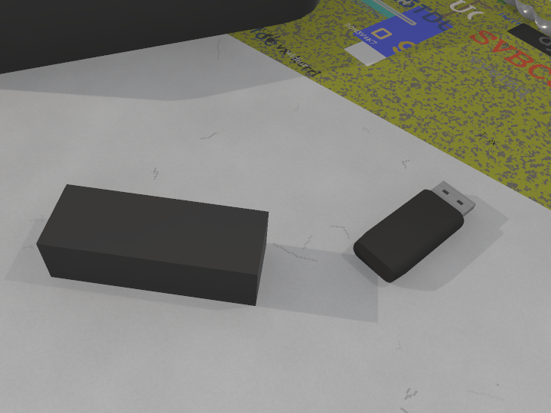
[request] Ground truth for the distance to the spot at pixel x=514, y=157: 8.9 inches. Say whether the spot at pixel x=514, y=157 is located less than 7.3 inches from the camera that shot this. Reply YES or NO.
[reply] NO
